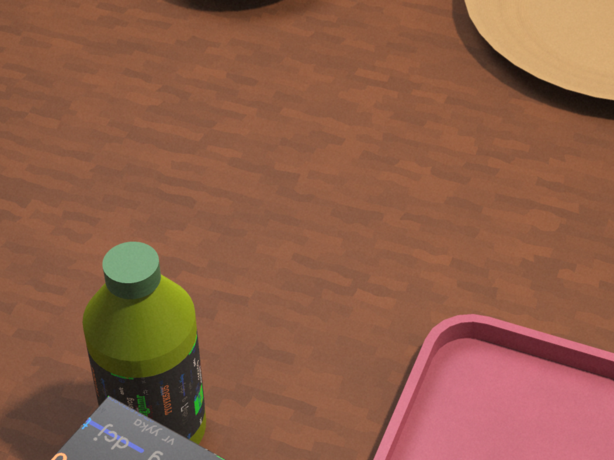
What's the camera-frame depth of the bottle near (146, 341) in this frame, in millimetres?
700 mm, roughly.

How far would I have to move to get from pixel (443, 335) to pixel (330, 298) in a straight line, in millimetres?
approx 86 mm

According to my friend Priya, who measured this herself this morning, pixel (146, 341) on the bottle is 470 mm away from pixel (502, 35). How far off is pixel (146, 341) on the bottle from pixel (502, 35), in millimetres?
I get 470 mm.

